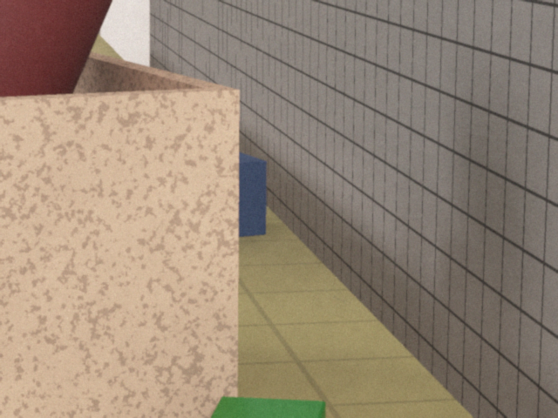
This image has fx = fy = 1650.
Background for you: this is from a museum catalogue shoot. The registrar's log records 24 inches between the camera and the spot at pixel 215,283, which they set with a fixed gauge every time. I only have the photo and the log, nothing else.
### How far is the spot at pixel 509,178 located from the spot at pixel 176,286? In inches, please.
Approx. 16.3 inches

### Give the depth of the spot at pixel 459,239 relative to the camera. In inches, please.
Approx. 42.5 inches

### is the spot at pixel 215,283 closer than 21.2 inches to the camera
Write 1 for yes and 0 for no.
0

